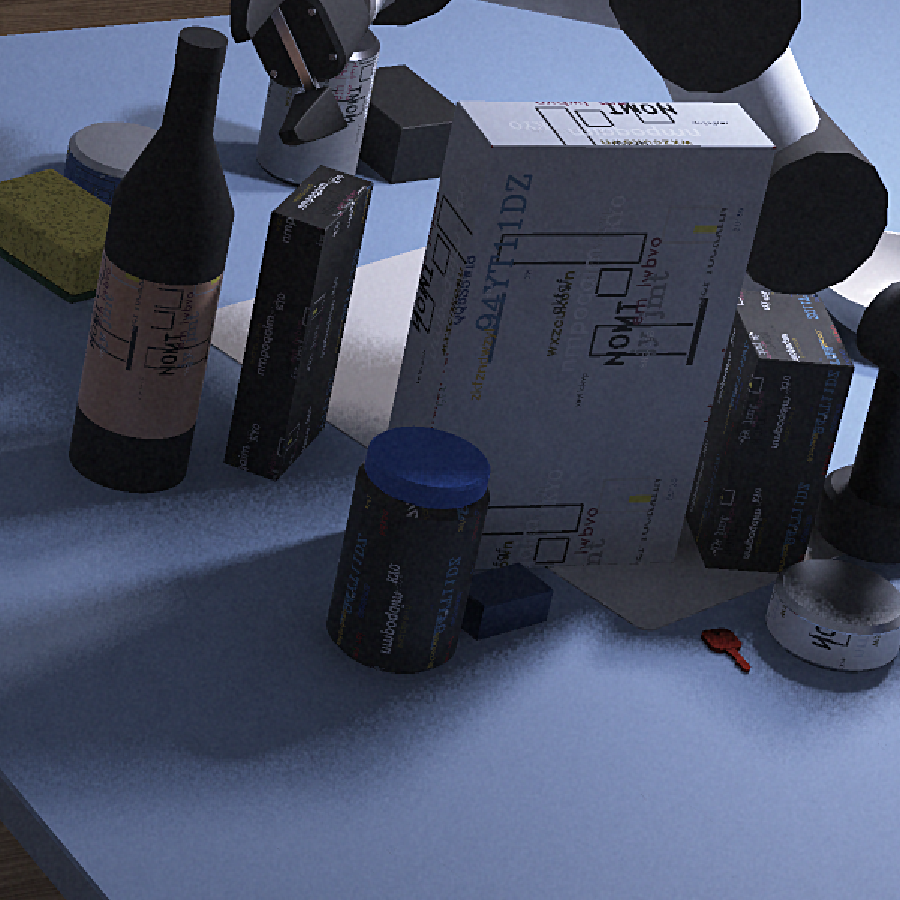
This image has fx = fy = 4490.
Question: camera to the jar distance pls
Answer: 265 centimeters

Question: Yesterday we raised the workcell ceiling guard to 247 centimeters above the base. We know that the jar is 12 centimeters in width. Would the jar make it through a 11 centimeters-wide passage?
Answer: no

